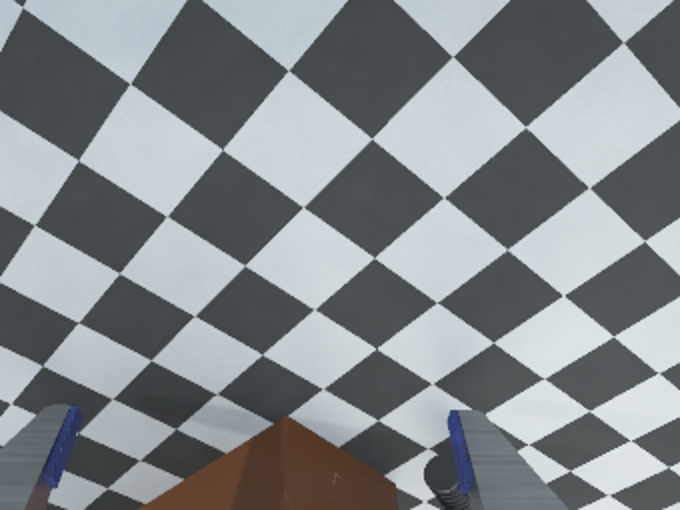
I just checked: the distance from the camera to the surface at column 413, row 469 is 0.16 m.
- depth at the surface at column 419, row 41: 0.09 m
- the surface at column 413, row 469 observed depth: 0.16 m
